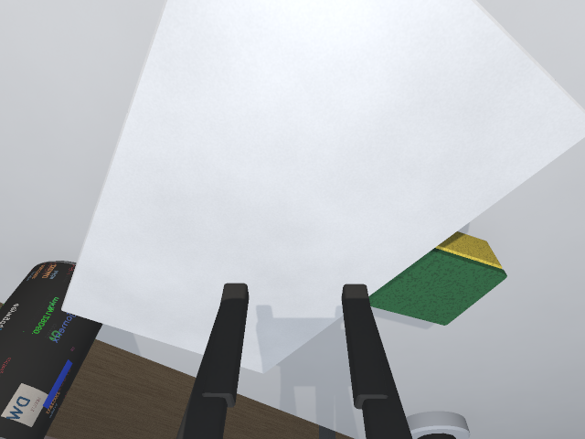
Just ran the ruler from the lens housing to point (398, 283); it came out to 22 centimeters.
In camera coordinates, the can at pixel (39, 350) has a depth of 21 centimeters.
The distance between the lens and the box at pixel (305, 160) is 12 centimeters.
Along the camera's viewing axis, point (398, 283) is 22 centimeters out.
